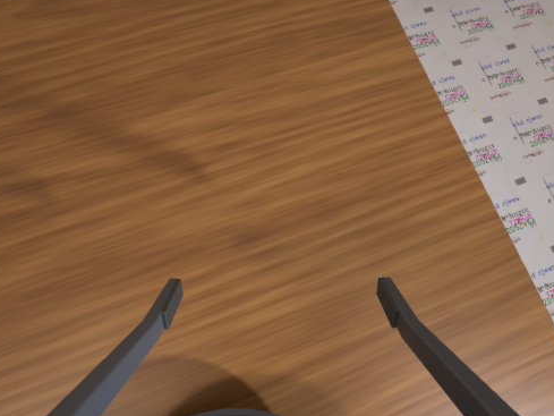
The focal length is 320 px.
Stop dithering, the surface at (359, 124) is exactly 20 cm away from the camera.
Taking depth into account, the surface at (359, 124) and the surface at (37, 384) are 22.1 cm apart.
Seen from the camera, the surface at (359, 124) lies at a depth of 20 cm.
